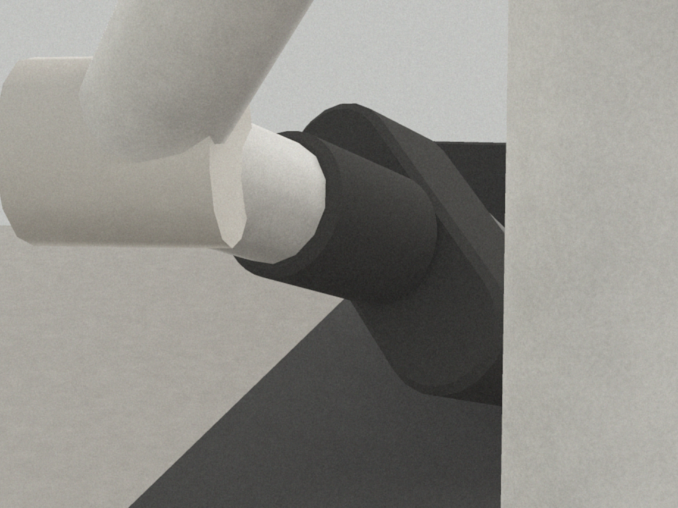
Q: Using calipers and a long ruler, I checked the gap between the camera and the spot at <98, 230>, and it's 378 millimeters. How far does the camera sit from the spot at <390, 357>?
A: Around 507 millimeters
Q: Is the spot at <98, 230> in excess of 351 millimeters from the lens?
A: Yes
